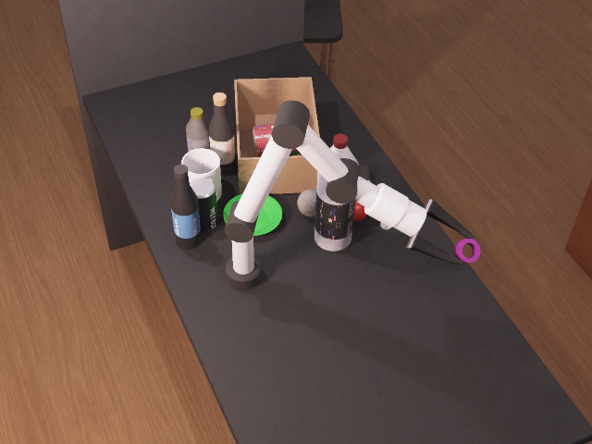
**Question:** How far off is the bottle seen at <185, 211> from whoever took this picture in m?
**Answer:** about 1.93 m

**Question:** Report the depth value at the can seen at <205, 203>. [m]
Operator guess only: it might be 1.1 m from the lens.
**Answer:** about 1.99 m

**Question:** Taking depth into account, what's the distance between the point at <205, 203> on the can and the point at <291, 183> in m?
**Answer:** about 0.25 m

